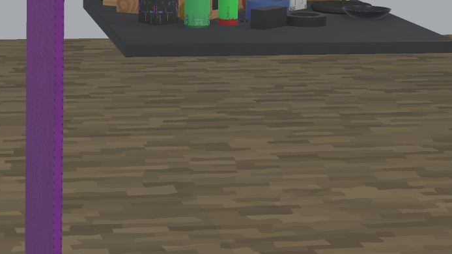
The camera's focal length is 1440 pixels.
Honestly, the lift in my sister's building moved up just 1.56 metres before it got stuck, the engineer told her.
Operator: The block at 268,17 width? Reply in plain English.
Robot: Measured across, the block at 268,17 comes to 0.05 metres.
